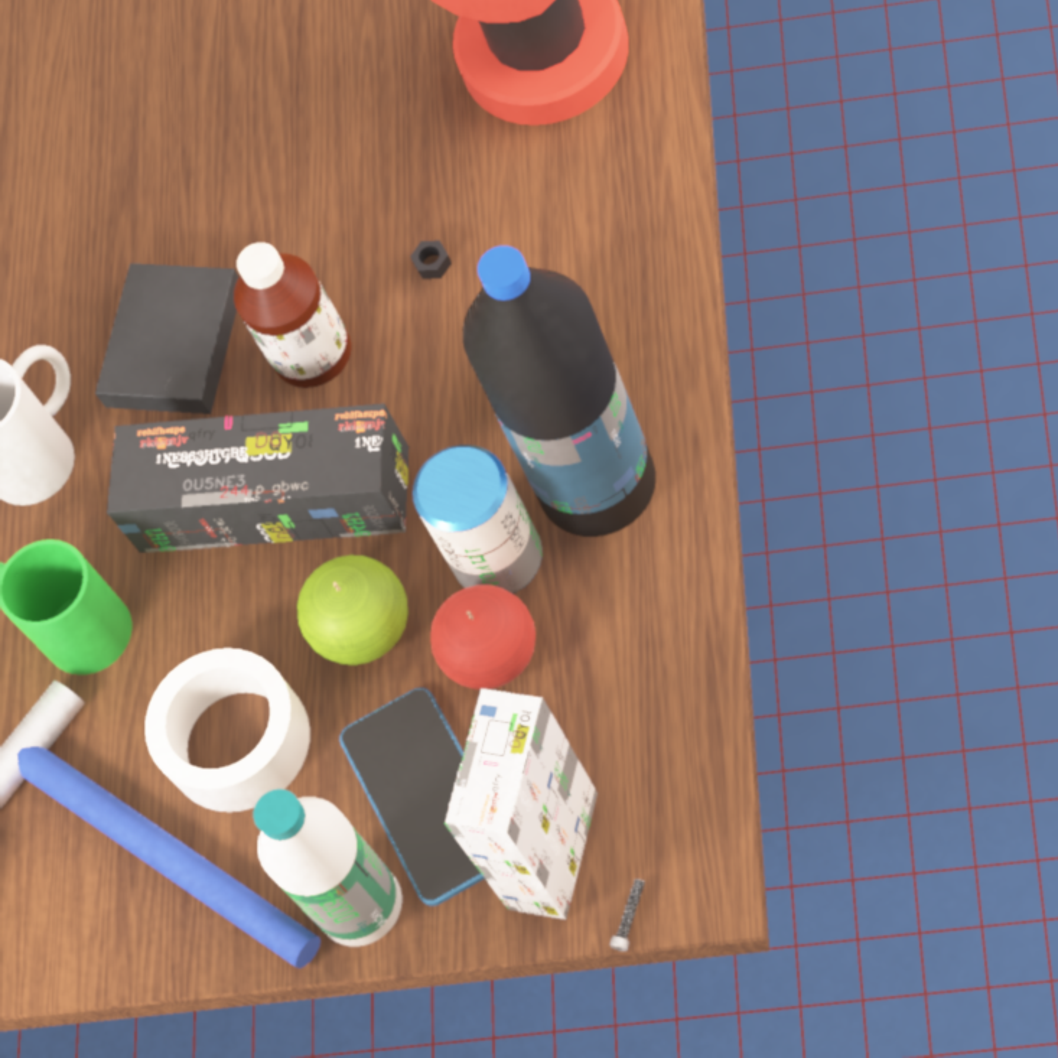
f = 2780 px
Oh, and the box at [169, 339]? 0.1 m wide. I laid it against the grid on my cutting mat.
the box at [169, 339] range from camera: 2.3 m
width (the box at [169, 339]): 0.1 m
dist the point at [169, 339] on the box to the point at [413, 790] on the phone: 0.5 m
